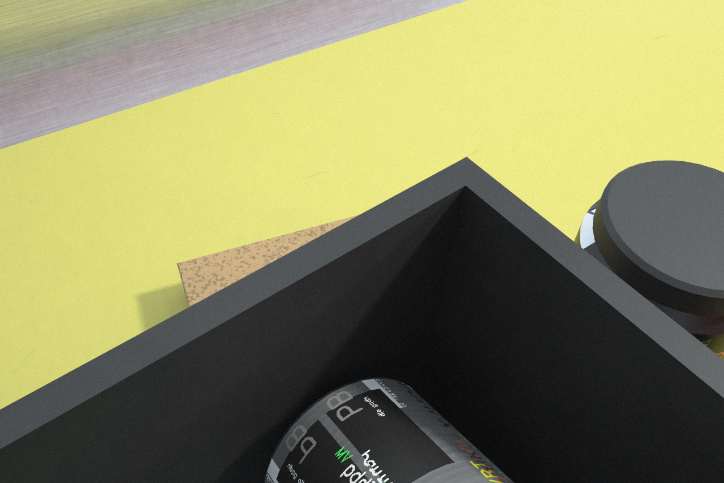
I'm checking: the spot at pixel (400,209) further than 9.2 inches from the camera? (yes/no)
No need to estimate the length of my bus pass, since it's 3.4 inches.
No

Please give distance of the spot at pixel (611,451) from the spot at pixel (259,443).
About 4.5 inches.

